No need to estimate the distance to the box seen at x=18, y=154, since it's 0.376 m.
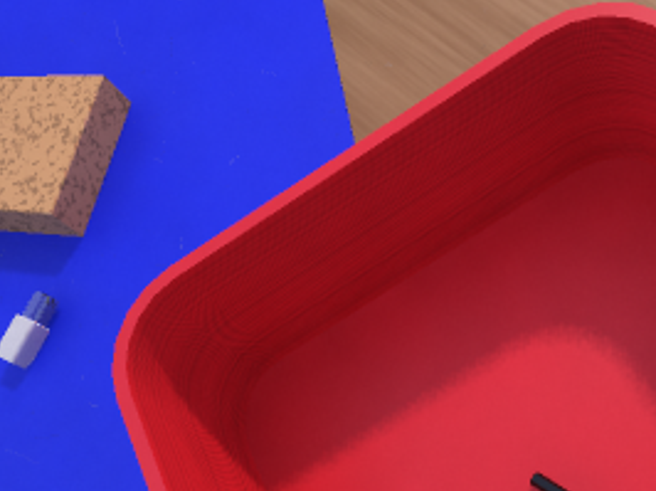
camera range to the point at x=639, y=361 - 0.243 m
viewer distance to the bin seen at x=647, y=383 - 0.239 m
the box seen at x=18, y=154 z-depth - 0.376 m
